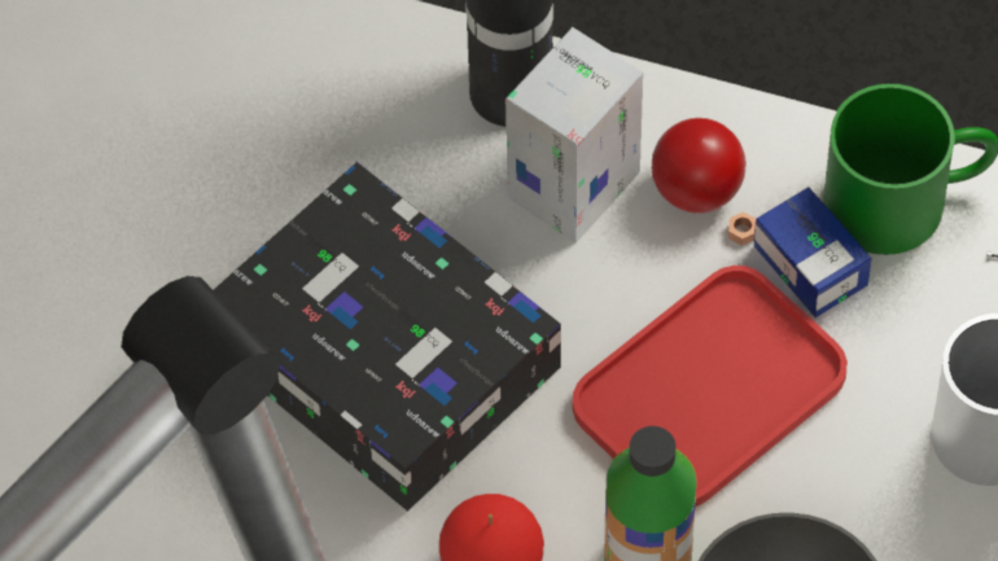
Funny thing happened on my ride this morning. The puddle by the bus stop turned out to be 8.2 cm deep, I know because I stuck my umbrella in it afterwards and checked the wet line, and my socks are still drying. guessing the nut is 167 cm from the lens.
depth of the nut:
282 cm
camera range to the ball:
277 cm
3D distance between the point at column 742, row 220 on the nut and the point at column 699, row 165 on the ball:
7 cm
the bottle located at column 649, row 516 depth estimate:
259 cm
